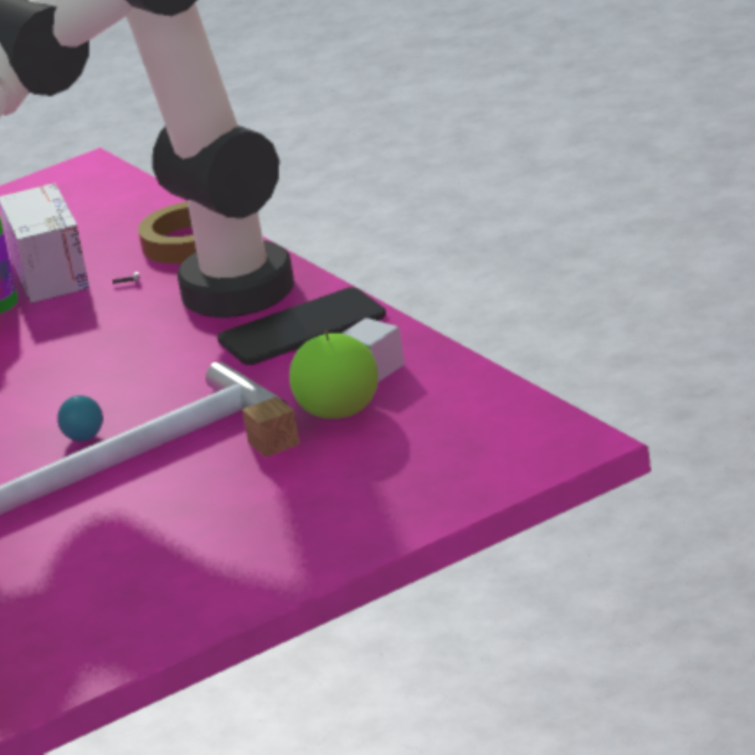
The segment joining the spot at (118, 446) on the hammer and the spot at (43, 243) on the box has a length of 40 cm.
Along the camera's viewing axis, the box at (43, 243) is 313 cm out.
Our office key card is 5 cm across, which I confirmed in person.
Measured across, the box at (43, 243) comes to 8 cm.
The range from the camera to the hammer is 278 cm.
